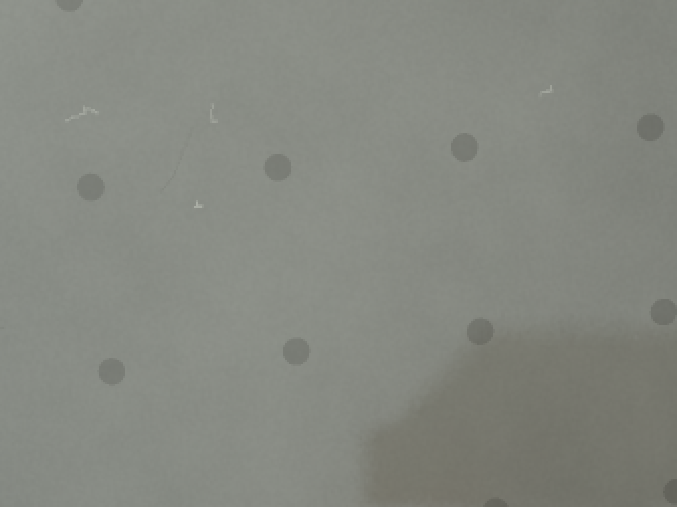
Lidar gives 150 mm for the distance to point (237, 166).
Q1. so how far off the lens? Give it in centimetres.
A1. 15 cm

